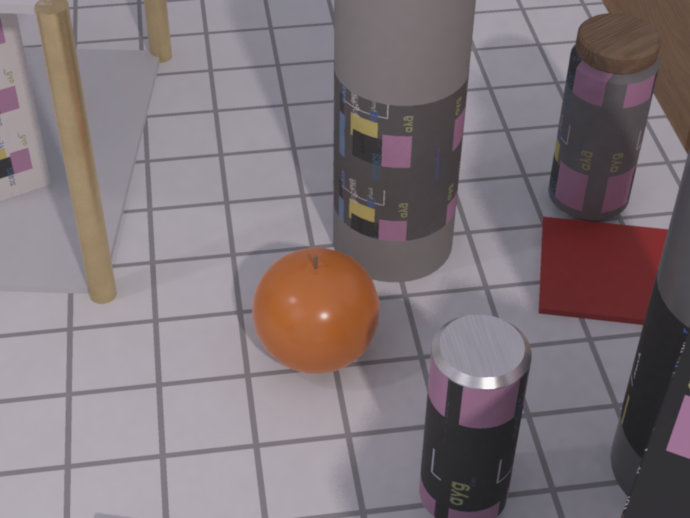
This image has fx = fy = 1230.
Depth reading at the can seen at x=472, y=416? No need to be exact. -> About 0.65m.
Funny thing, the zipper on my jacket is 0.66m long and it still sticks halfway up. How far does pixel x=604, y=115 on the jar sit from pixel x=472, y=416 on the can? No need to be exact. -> About 0.29m.
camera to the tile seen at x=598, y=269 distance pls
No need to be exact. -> About 0.88m.
